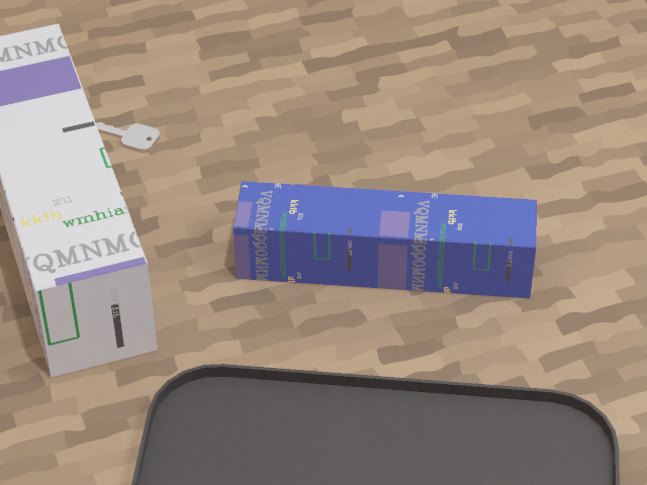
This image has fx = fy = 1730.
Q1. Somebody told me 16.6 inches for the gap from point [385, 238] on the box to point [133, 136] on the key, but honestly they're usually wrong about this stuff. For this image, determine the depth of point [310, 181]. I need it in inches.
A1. 43.5 inches

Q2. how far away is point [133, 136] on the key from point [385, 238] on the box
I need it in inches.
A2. 8.3 inches

